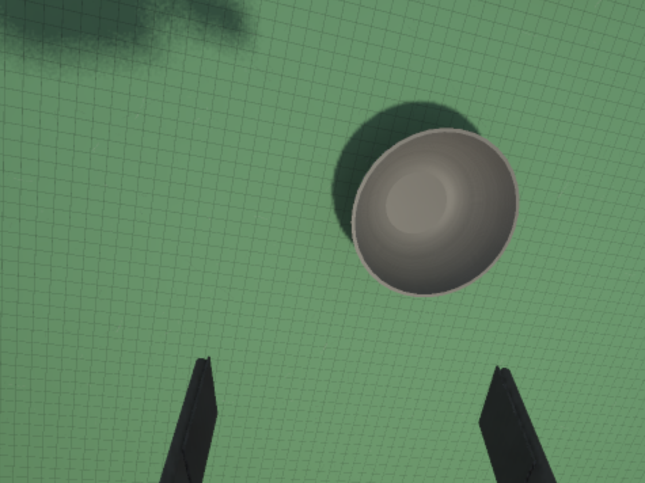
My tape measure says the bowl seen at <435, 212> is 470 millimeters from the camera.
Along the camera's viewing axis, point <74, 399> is 471 millimeters out.
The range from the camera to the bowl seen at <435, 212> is 470 millimeters.
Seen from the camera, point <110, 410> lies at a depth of 482 millimeters.
